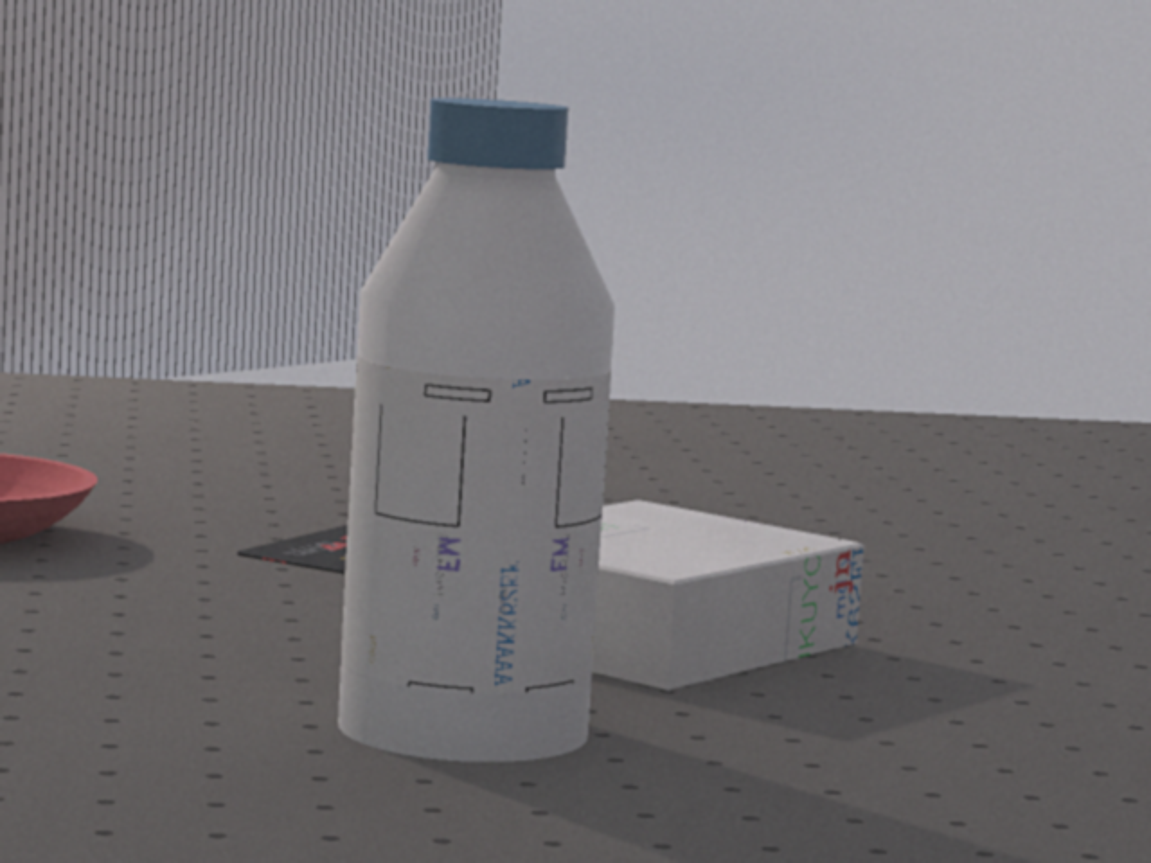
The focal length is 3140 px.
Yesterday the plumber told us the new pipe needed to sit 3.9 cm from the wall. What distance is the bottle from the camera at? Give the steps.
Actual span ~ 14.0 cm
Opposite edges: (461, 759), (499, 102)
Span in pixels = sqrt((499 - 461)**2 + (759 - 102)**2) = 658 px
Distance = focal length * actual span / span in pixels = 3140 * 14.0 / 658 = 66.8 cm
